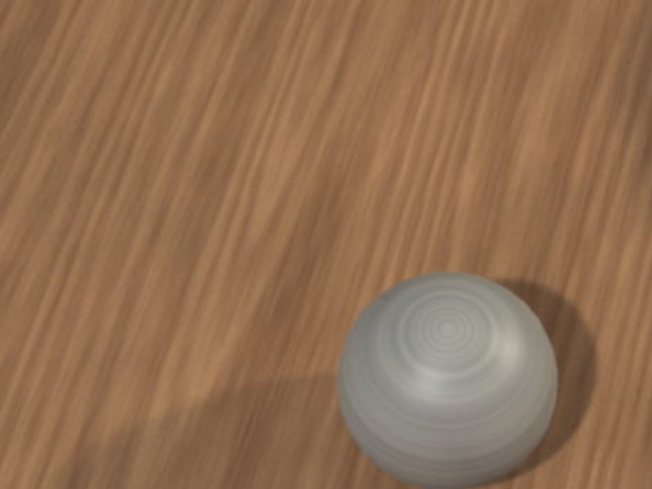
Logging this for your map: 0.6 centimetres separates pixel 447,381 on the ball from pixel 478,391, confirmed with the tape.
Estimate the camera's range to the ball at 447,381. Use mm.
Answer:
306 millimeters.
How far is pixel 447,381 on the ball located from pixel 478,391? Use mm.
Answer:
6 millimeters.
